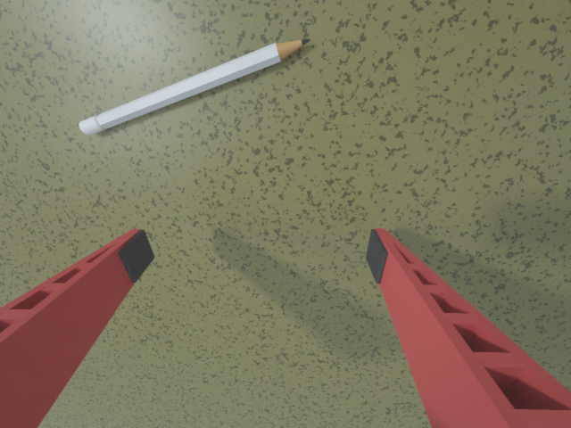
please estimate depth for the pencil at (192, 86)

Approximately 10.6 cm.

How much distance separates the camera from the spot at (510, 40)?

9.2 cm or so.

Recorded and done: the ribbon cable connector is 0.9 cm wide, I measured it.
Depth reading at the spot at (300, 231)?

Roughly 13.4 cm.

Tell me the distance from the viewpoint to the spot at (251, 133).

Around 11.7 cm.

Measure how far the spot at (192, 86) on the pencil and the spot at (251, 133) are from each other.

Estimated: 3.3 cm.

